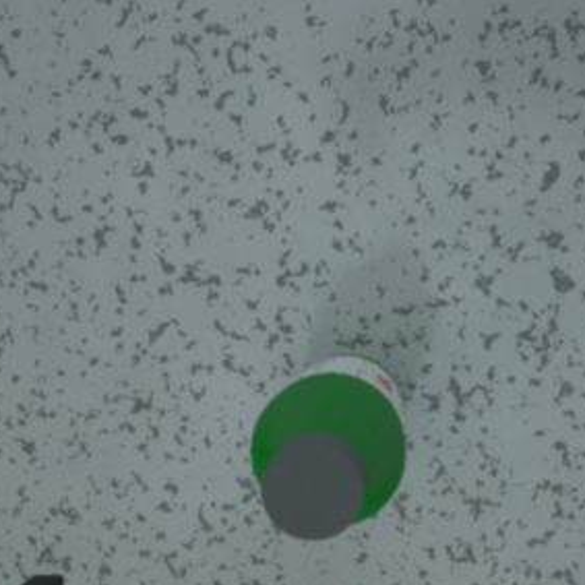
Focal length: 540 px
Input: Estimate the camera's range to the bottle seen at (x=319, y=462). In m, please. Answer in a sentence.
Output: It's 0.15 meters away.
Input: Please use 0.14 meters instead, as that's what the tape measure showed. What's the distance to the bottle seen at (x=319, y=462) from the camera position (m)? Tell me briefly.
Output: 0.14 meters from the camera.
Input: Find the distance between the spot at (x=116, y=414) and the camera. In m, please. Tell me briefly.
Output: Depth: 0.282 meters.
